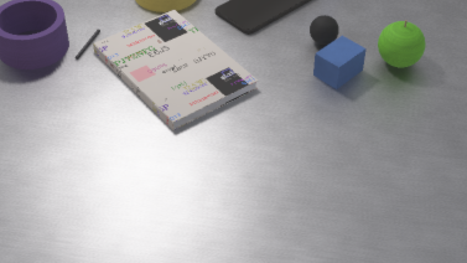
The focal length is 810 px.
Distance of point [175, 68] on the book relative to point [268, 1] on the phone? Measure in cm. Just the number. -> 20.1
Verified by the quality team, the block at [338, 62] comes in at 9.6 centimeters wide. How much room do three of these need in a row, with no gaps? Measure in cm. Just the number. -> 28.8
